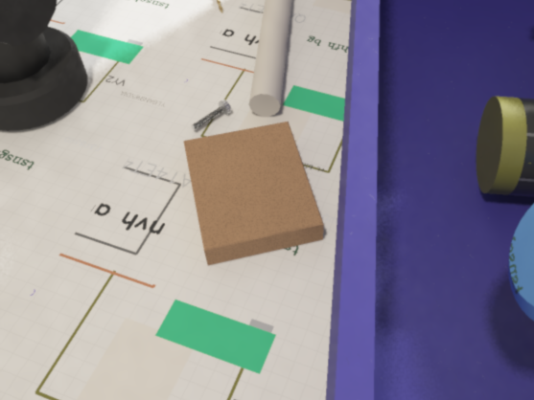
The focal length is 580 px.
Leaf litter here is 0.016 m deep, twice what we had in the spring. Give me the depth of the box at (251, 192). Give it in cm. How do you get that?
Actual size ≈ 7.9 cm
Edge pixels: (195, 203), (308, 180)
Apparent size = sqrt((308 - 195)^2 + (203 - 180)^2) = 115 px
Distance from the camera = focal length * actual size / apparent size = 580 * 7.9 / 115 = 39.8 cm
